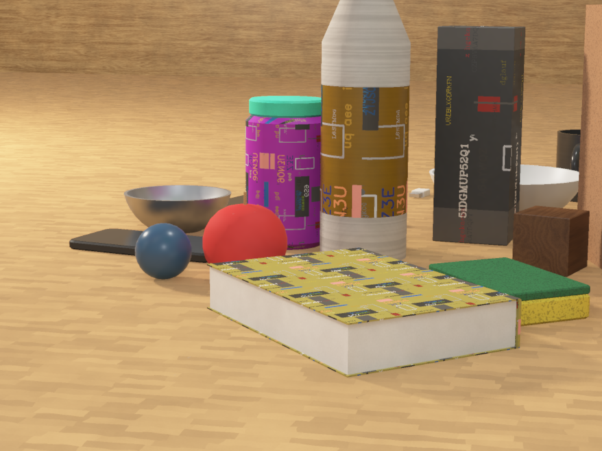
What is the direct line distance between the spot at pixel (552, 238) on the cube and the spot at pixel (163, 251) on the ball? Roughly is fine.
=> 0.31 m
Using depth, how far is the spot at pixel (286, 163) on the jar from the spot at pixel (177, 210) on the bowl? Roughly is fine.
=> 0.13 m
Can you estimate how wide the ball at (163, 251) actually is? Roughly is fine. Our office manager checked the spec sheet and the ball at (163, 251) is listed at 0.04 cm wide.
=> That 0.04 cm doesn't fit this picture. I'd estimate 0.04 m.
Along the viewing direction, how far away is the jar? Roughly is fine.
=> 1.07 m
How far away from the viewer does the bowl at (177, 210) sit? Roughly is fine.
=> 1.14 m
